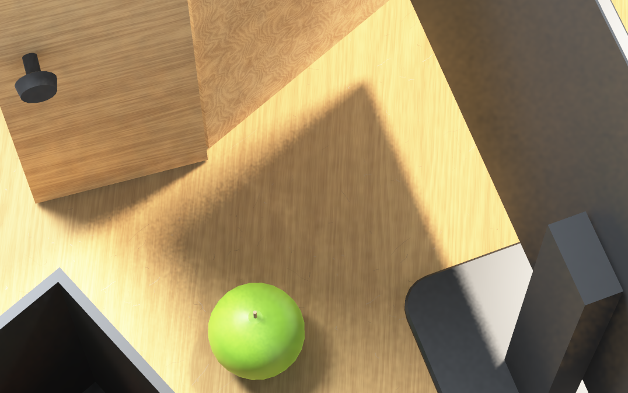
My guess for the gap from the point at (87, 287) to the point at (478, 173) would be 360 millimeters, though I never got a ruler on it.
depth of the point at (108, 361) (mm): 1223
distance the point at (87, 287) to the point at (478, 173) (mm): 313
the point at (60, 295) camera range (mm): 1180
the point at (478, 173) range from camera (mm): 1429
